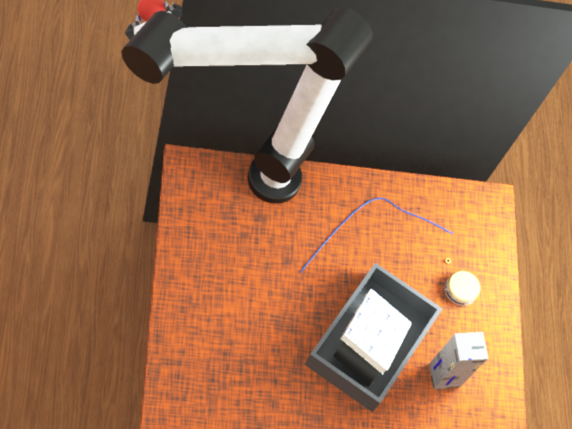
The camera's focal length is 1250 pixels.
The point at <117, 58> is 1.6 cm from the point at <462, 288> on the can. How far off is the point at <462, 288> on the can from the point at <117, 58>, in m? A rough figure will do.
1.6 cm can't be right. It looks like about 1.6 meters.

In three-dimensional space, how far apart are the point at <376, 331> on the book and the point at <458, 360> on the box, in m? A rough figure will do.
0.2 meters

